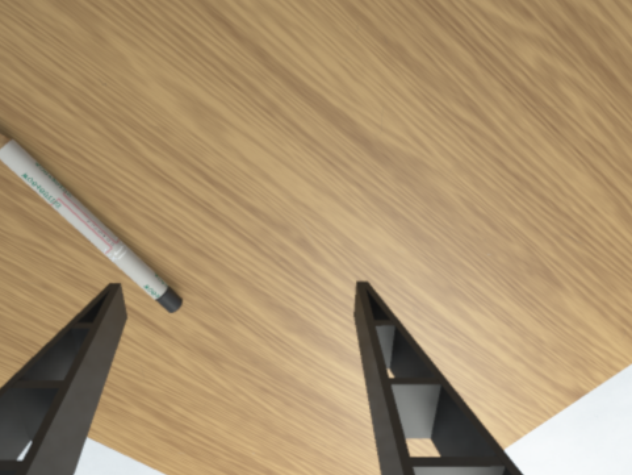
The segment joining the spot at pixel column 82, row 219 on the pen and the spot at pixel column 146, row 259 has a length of 0.037 m.
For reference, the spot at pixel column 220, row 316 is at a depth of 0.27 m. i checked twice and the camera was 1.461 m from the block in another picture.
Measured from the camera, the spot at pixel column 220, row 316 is 0.27 m away.
